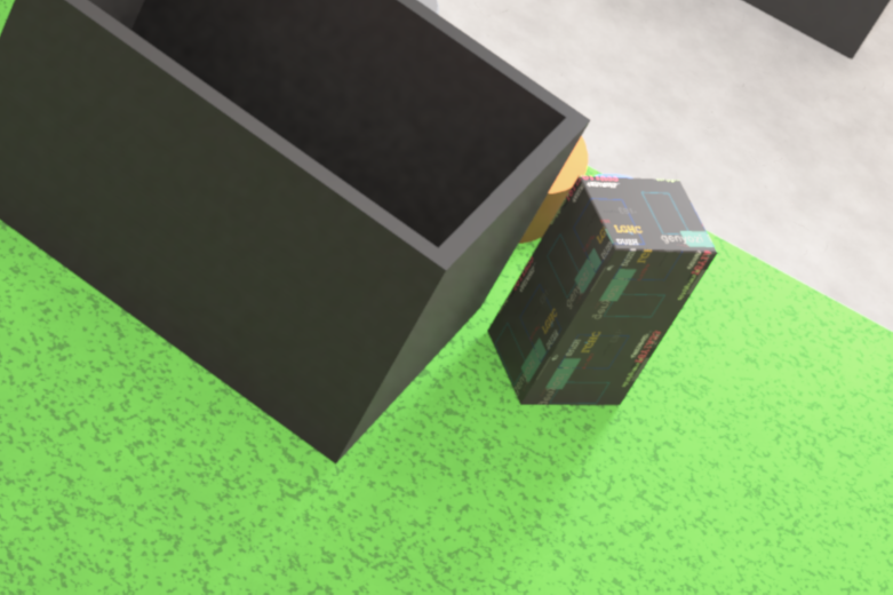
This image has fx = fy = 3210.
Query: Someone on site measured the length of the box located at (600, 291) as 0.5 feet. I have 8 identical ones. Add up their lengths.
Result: 4 feet
